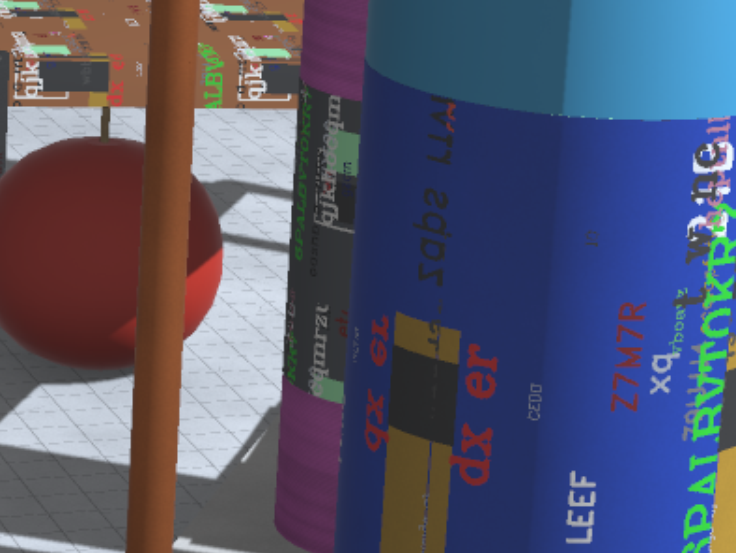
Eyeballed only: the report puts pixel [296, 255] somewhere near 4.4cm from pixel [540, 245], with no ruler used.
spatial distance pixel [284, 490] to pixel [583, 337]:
20.1cm
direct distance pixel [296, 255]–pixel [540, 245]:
18.3cm
